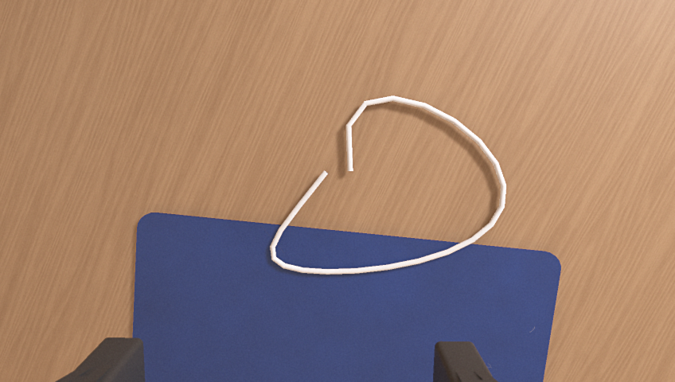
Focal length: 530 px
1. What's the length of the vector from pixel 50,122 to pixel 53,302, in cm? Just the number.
11.5
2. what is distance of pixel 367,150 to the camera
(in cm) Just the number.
31.8
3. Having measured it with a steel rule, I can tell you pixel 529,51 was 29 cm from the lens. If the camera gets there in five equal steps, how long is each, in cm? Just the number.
5.8
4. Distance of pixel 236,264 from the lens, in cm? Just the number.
31.1
